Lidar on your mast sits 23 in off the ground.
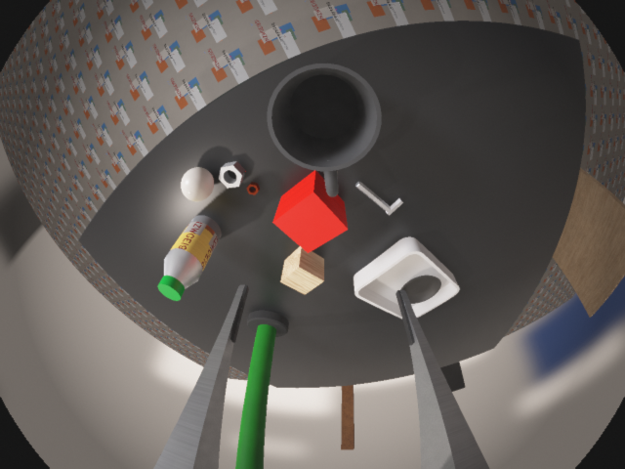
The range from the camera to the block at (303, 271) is 11 in.
